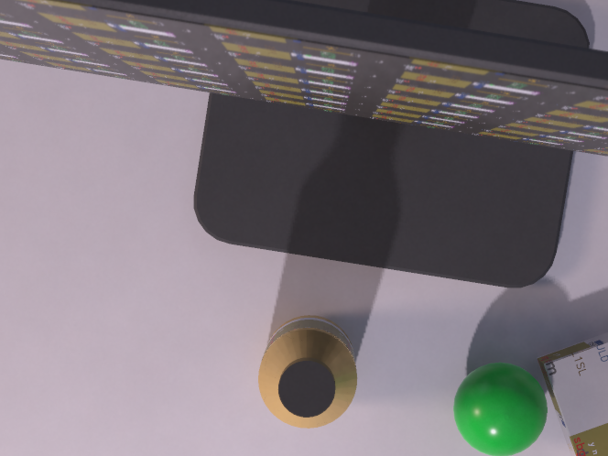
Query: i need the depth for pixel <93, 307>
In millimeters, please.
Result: about 833 mm
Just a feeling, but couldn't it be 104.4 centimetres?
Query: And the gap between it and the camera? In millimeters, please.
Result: about 833 mm
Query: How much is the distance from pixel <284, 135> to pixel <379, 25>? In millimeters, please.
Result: about 490 mm
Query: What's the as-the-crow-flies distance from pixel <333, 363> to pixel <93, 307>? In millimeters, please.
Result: about 174 mm
